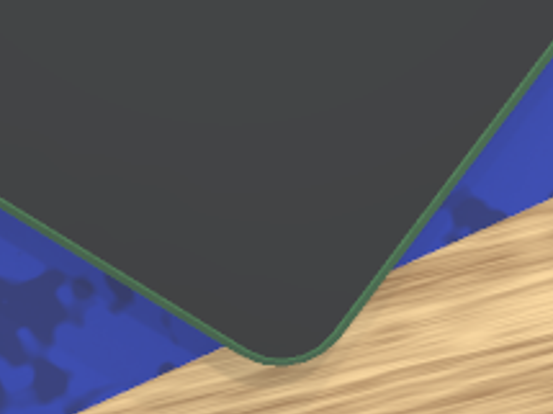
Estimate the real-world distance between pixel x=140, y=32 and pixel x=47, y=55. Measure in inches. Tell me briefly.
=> Roughly 0.5 inches.
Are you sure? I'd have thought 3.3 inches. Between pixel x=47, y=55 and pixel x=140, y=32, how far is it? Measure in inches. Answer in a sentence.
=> The distance is about 0.5 inches.
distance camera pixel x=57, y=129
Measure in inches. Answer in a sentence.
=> I'd estimate 5.8 inches.
